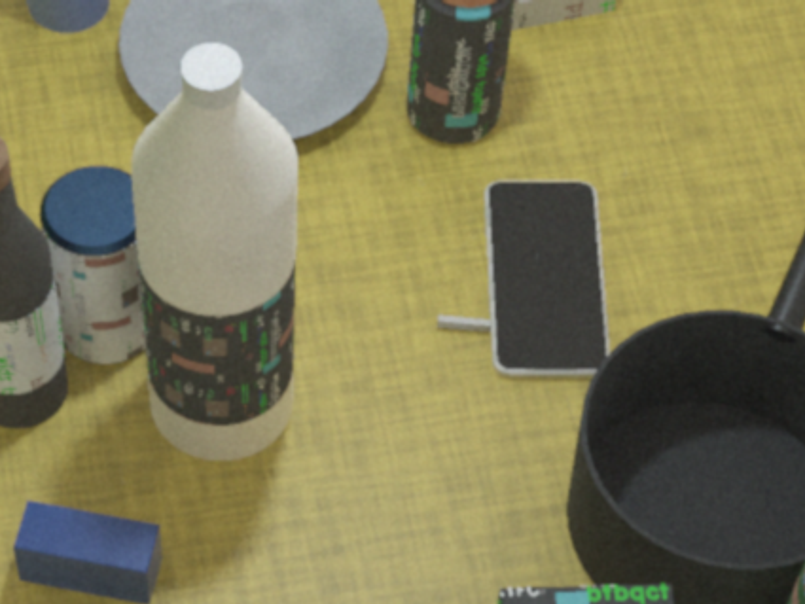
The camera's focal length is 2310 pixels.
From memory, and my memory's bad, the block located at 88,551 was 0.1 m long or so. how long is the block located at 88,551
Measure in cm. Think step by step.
Depth ~ 132.7 cm
Endpoints: (15, 538), (160, 566)
Apparent span = sqrt((160 - 15)**2 + (566 - 538)**2) = 148 px
True span = depth * apparent span / focal length = 132.7 * 148 / 2310 = 8.5 cm
